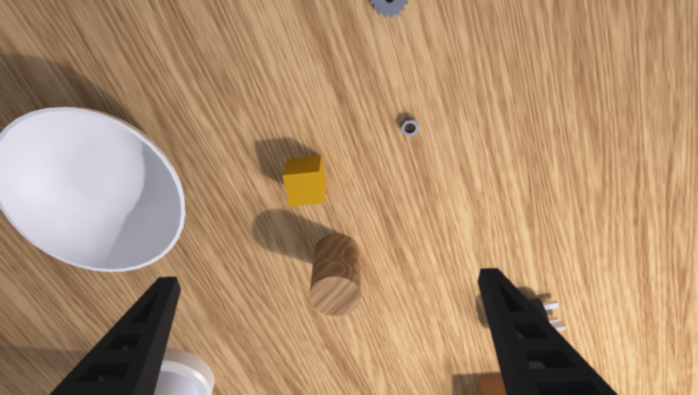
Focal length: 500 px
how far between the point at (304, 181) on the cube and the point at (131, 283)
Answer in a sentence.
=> In the real scene, the point at (304, 181) on the cube and the point at (131, 283) are separated by 22.1 centimetres, point to point.
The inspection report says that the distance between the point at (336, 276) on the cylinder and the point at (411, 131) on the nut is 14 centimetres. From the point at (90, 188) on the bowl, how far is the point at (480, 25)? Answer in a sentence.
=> Taking depth into account, the point at (90, 188) on the bowl and the point at (480, 25) are 36.7 centimetres apart.
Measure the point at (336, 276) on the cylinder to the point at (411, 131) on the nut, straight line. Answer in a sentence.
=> A string stretched from the point at (336, 276) on the cylinder to the point at (411, 131) on the nut would measure 14 centimetres.
